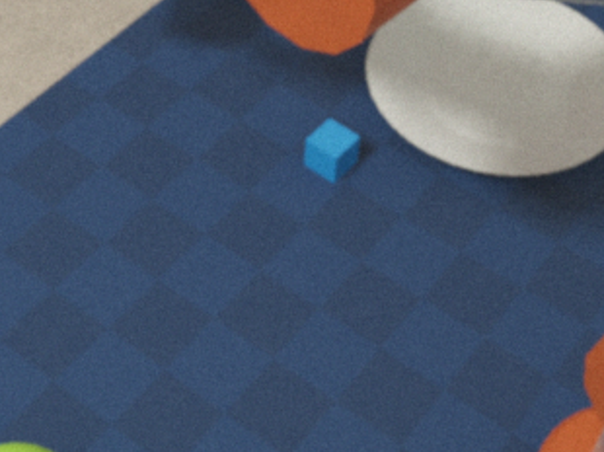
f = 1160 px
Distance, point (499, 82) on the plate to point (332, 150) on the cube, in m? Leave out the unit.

0.162

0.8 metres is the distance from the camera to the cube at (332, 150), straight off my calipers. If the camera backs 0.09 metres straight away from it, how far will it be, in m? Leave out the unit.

0.89

